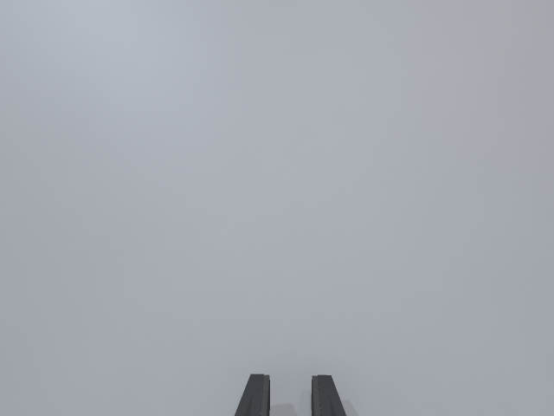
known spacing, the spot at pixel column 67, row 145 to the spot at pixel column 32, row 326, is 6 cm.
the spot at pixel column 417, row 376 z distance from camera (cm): 10
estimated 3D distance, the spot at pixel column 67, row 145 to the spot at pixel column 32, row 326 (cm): 6
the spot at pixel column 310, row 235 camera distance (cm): 12
